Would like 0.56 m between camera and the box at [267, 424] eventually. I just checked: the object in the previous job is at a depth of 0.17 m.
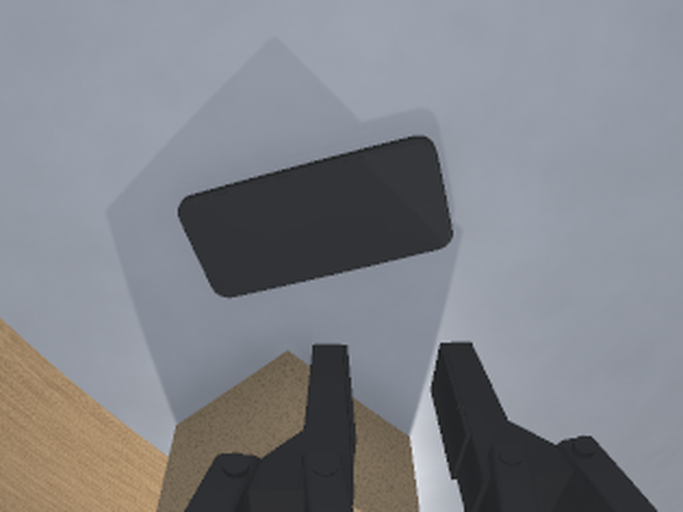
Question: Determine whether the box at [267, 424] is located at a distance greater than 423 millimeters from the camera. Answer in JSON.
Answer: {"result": false}

